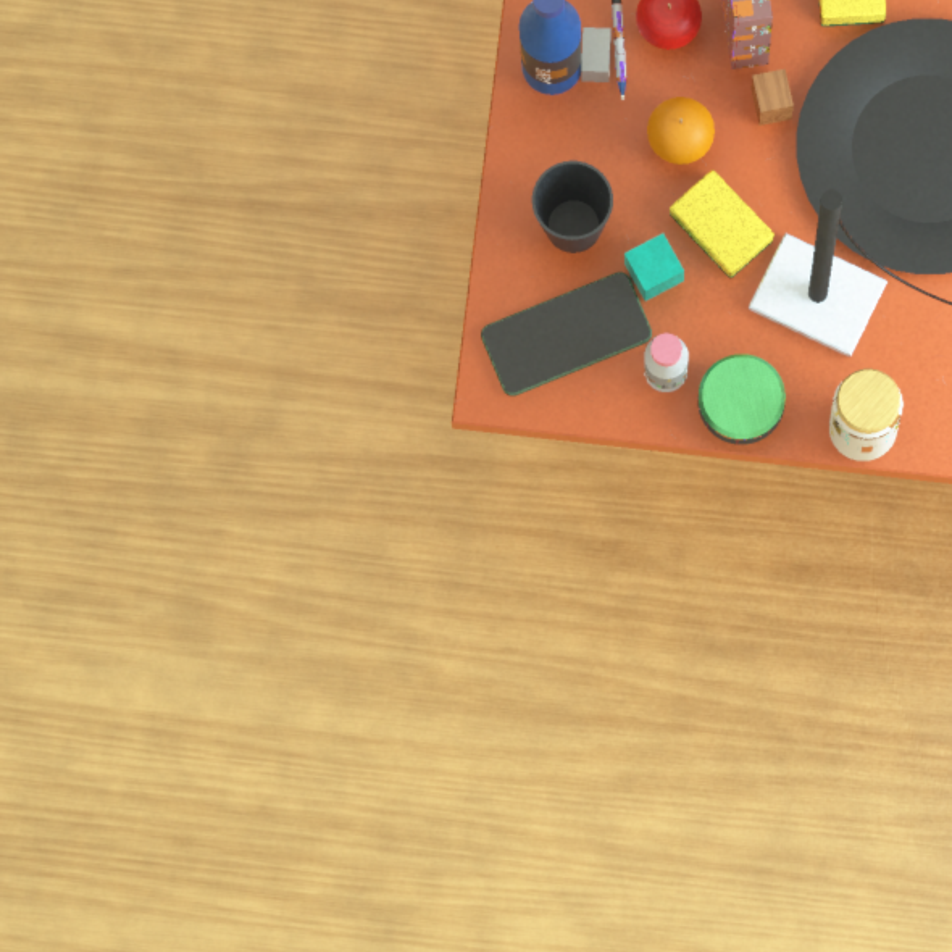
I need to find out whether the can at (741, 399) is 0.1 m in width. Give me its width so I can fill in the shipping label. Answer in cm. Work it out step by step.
Distance ≈ 517.1 cm
Opposite edges: (699, 399), (784, 399)
Size in pixels = 784 − 699 = 85 px
Focal length ≈ 5320 px
Physical size = distance × size in pixels / focal length = 517.1 × 85 / 5320 = 8.3 cm
